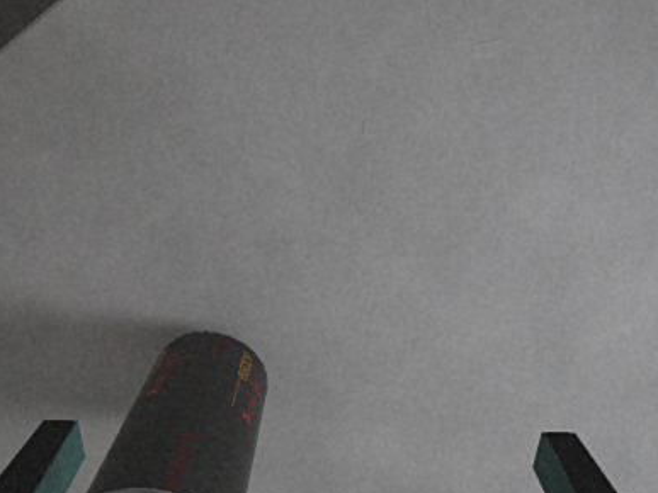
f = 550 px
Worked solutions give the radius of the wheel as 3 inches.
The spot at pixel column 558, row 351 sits 12 inches from the camera.
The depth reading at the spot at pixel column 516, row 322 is 12 inches.
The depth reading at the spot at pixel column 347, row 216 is 11 inches.
